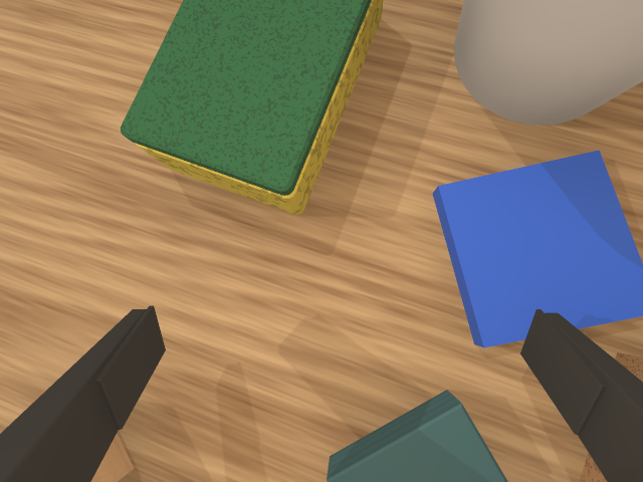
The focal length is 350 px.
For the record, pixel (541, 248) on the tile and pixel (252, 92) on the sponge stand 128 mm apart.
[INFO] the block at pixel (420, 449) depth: 120 mm
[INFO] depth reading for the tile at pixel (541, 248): 138 mm
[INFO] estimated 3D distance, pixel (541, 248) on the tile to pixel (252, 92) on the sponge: 128 mm
